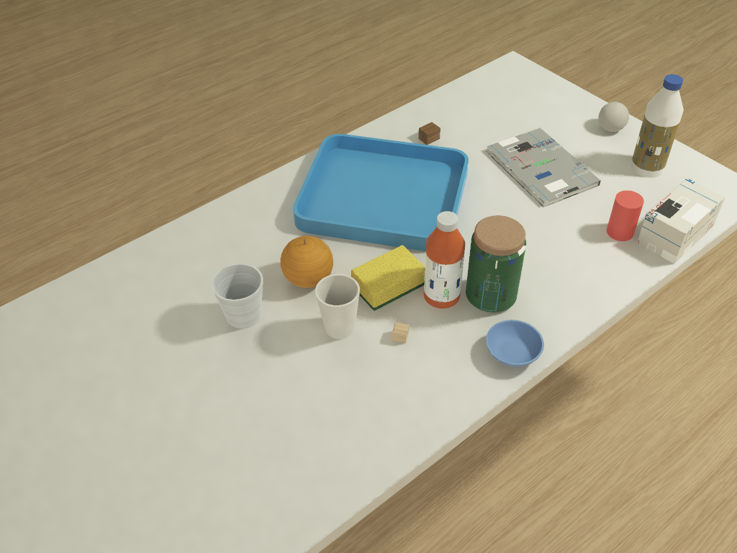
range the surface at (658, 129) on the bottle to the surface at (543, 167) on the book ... 0.21 meters.
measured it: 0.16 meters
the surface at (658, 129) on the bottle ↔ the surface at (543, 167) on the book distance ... 0.16 meters.
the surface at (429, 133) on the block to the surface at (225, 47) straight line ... 1.29 meters.
